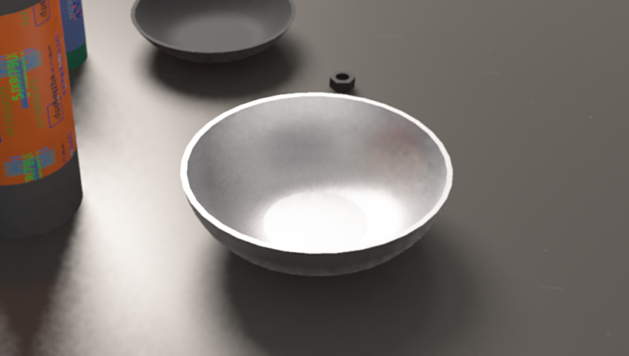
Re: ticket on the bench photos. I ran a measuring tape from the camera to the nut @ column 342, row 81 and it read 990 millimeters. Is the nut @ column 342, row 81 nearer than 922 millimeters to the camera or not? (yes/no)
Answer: no
